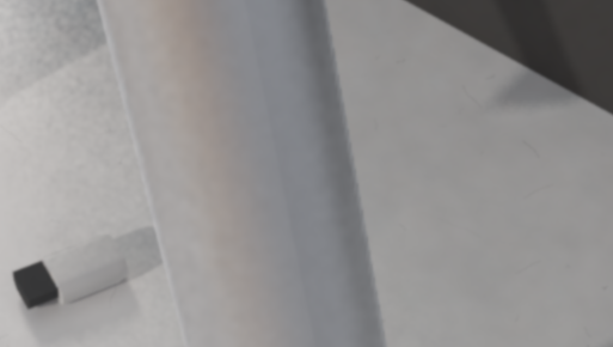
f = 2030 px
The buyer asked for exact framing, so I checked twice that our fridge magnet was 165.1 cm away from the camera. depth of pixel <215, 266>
Around 54.7 cm

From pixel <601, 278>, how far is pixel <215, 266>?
Around 59.2 cm

